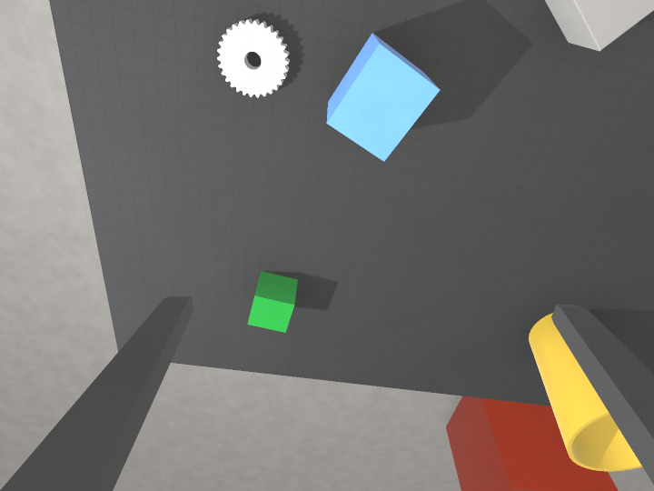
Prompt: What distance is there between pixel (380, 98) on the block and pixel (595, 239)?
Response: 230 millimetres

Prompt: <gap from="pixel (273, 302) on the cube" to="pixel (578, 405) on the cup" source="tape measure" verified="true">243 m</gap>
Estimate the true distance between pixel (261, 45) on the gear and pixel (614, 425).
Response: 406 millimetres

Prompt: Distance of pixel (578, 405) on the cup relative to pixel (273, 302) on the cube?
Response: Roughly 243 millimetres. The 243 m figure must have the wrong number or unit.

